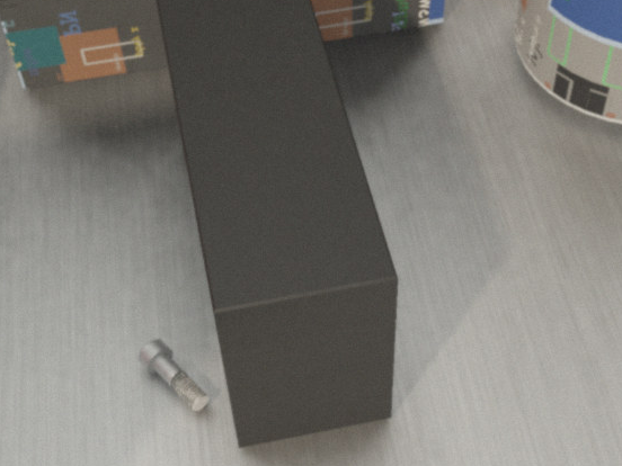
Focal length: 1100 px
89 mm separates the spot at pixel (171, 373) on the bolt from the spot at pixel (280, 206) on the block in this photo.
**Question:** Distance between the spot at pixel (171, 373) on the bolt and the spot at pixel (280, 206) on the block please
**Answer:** 89 mm

